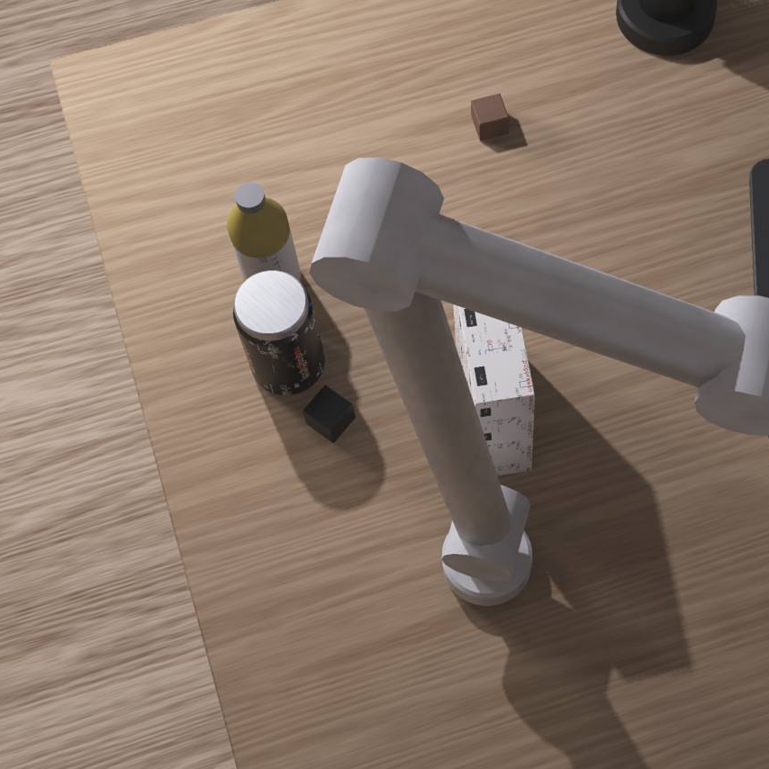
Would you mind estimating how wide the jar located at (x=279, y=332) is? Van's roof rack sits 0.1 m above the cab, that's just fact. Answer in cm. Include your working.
Distance from the camera ≈ 163.9 cm
Opposite edges: (242, 345), (315, 320)
Size in pixels = √((315 − 242)² + (345 − 320)²) = 77 px
Focal length ≈ 1590 px
Physical size = distance from the camera × size in pixels / focal length = 163.9 × 77 / 1590 = 7.9 cm
